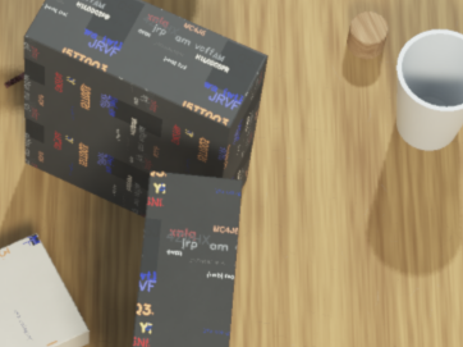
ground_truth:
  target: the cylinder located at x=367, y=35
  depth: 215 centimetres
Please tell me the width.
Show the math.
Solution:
Depth ~ 215.0 cm (from the question)
Opposite edges: (350, 31), (386, 40)
Size in the image = sqrt((386 - 350)**2 + (40 - 31)**2) = 37 px
Focal length ~ 2430 px
Real size = depth * size in the image / focal length = 215.0 * 37 / 2430 = 3.3 cm
